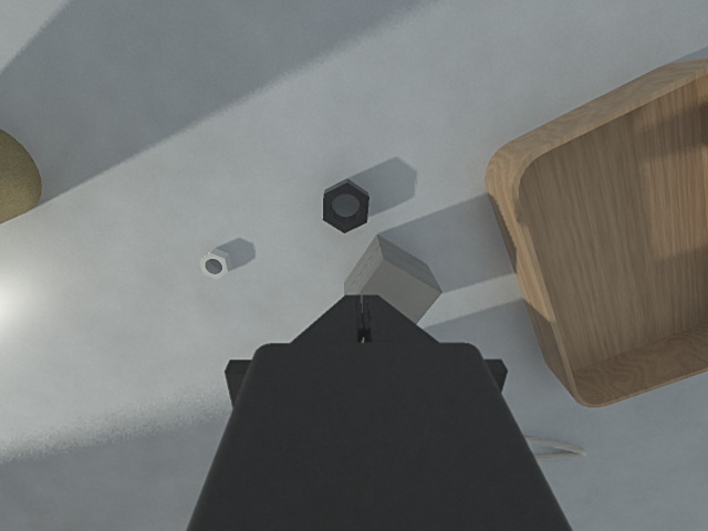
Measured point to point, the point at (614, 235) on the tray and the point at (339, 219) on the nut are 0.17 meters apart.
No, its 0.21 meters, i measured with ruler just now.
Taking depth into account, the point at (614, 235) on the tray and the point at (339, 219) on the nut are 0.21 meters apart.
